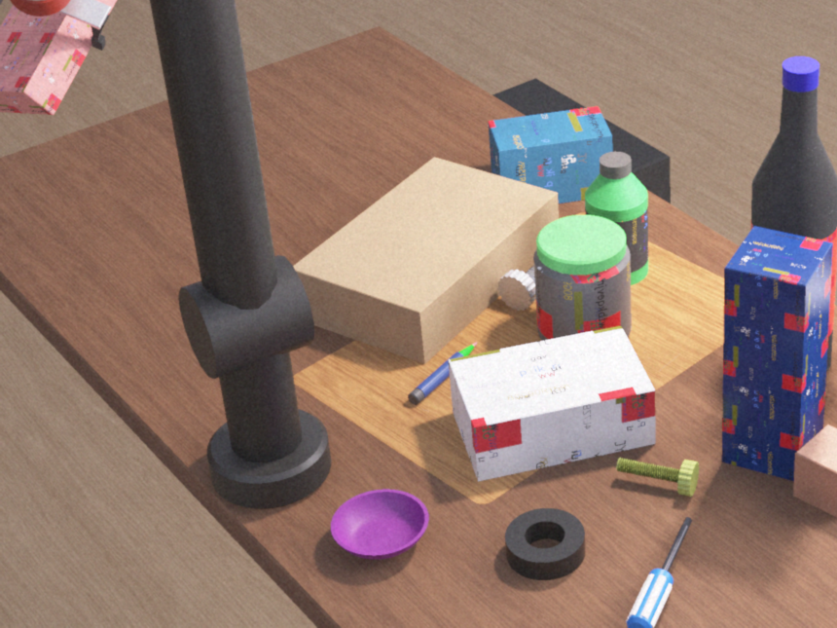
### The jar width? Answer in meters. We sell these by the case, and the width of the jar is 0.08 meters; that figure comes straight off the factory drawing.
0.08 meters

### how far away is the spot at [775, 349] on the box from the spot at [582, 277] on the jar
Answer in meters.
0.22 meters

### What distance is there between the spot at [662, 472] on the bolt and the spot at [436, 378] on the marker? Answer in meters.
0.23 meters

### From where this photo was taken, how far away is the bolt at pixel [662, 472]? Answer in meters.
1.36 meters

